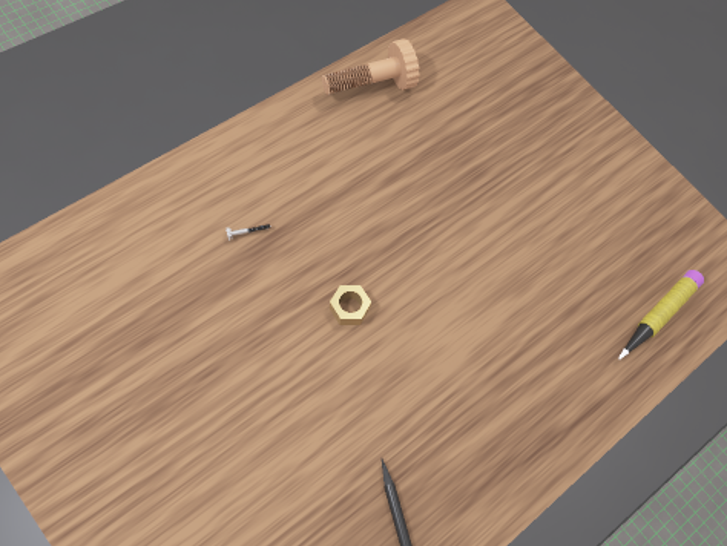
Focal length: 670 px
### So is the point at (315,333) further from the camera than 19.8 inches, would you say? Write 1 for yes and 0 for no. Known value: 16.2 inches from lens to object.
0

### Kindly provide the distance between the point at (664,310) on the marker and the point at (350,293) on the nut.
8.1 inches.

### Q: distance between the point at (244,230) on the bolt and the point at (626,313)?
10.1 inches.

